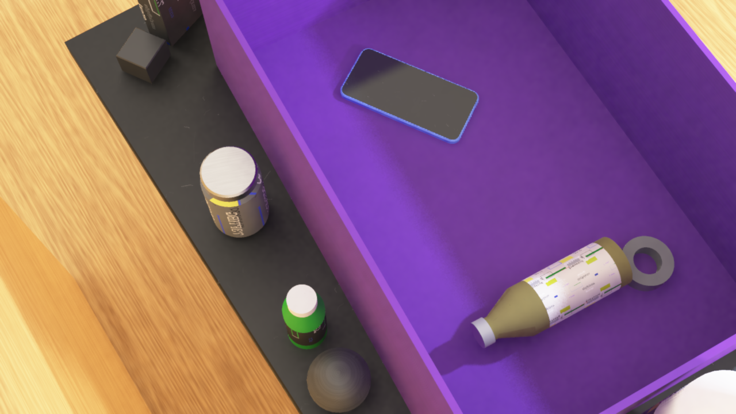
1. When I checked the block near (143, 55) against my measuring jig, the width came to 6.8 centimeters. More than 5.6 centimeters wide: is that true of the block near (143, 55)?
Yes
